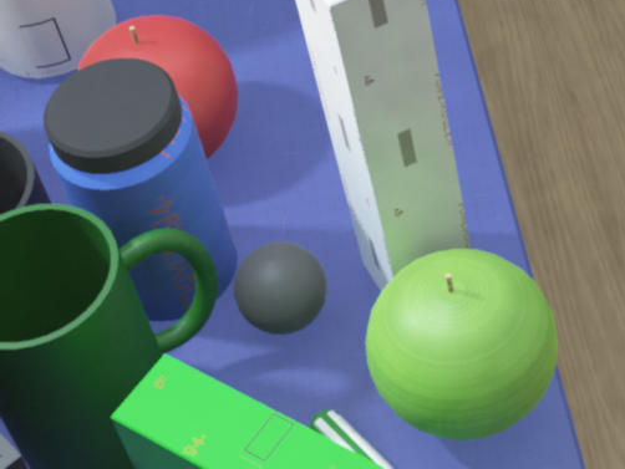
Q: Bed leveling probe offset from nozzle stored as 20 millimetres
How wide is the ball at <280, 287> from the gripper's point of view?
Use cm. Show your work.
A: Distance from the camera ≈ 81.3 cm
Opposite edges: (234, 287), (326, 287)
Size in pixels = 326 - 234 = 92 px
Focal length ≈ 1790 px
True size = distance from the camera × size in pixels / focal length = 81.3 × 92 / 1790 = 4.2 cm
